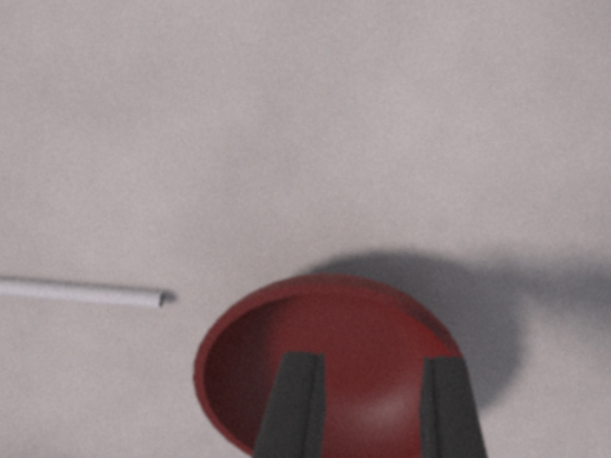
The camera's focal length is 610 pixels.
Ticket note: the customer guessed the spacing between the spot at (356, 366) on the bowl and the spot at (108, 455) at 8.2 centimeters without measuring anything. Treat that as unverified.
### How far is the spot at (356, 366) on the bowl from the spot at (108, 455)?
11 centimeters

